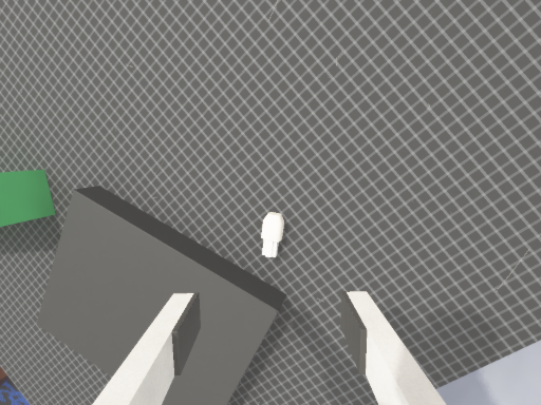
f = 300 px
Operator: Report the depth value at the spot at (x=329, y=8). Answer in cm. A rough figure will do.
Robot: 22
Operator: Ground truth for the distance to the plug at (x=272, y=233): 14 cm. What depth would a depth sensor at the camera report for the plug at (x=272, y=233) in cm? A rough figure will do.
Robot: 14
